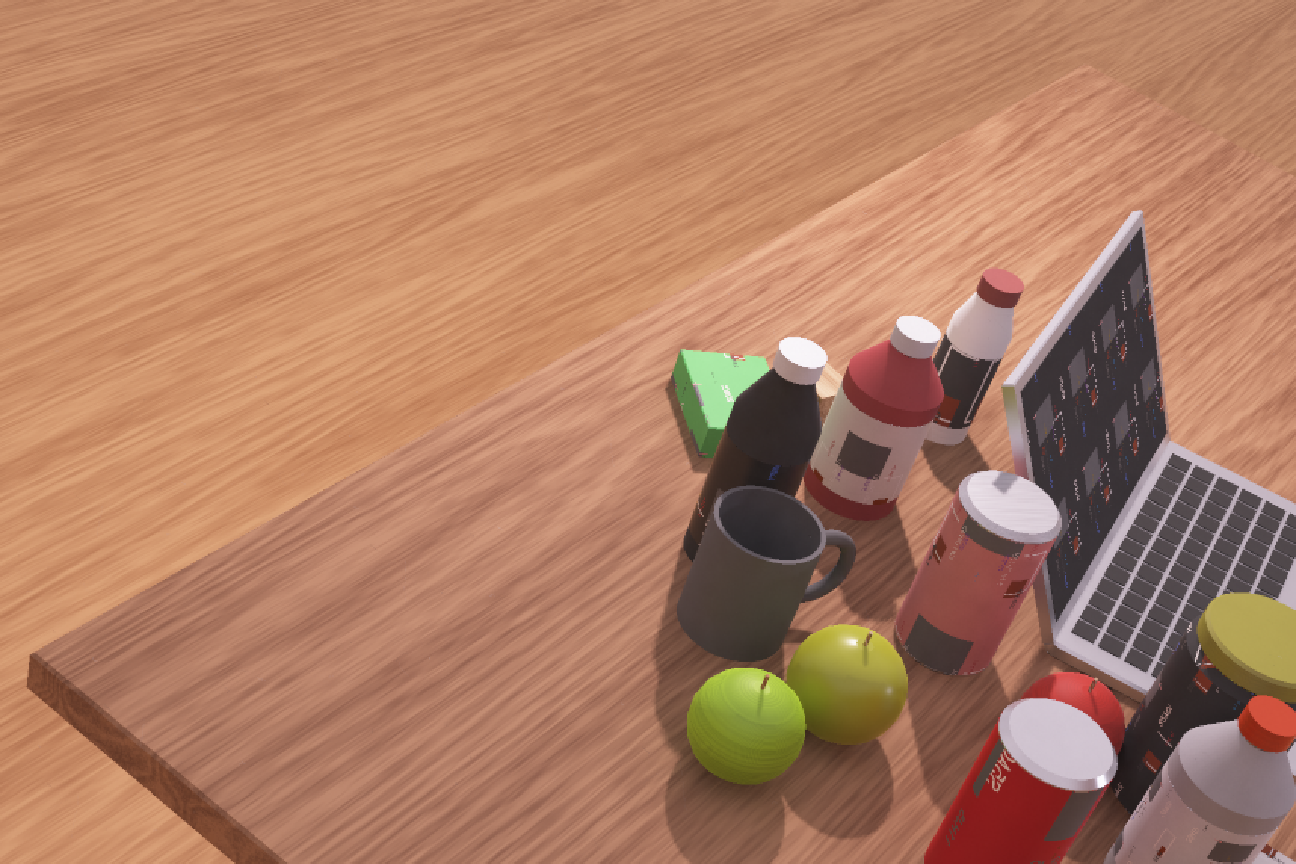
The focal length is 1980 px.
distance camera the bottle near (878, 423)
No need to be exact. 131 cm
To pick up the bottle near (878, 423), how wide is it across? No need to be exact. 6 cm
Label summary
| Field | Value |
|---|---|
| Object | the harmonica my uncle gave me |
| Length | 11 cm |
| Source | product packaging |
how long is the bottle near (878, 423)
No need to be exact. 15 cm
